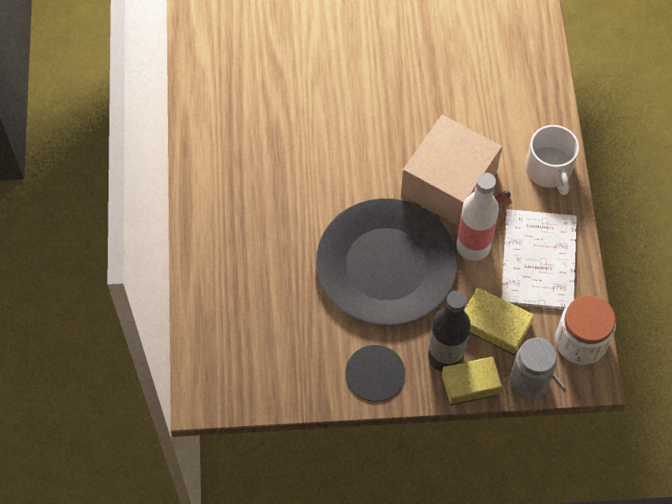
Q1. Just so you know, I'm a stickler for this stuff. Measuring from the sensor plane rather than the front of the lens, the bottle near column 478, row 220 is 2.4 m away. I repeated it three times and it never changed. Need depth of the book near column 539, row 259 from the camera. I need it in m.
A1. around 2.52 m

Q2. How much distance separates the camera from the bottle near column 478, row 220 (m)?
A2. 2.4 m

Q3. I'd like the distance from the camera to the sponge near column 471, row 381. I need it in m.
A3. around 2.39 m

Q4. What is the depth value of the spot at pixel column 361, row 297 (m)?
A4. around 2.49 m

